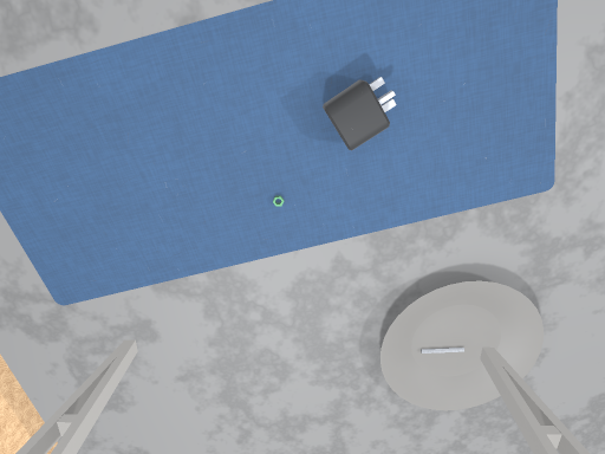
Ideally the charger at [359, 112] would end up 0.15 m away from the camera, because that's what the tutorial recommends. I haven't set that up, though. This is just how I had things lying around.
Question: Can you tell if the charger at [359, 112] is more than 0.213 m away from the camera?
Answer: yes

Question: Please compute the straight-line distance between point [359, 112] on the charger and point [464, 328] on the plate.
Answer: 0.293 m

